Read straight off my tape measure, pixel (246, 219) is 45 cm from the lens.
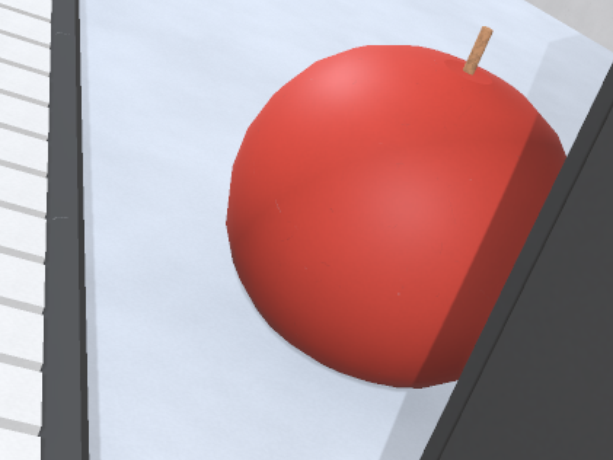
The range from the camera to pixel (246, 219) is 45 cm.
